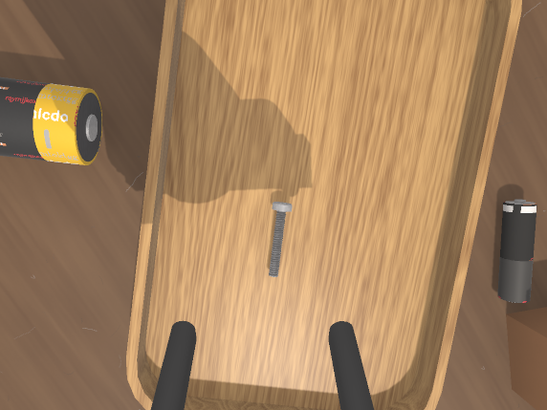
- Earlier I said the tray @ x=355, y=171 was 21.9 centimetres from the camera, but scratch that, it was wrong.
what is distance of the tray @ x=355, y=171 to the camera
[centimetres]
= 19.9
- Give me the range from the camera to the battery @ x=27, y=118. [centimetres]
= 15.4
